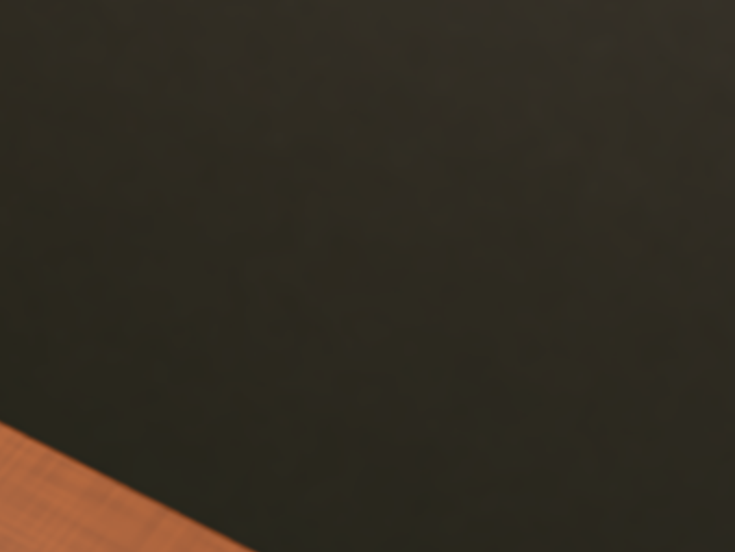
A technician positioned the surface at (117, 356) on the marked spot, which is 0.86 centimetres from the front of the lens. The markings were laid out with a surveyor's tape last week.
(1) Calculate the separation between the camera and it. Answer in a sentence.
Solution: About 100.2 centimetres, going by the photo. Is 0.86 centimetres a typo?
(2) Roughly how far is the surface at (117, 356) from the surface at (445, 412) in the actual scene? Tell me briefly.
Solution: 22.2 centimetres
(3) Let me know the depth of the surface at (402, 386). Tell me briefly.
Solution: Close to 88.7 centimetres.
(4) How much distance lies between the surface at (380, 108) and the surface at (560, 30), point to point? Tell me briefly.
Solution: Approximately 10.5 centimetres.
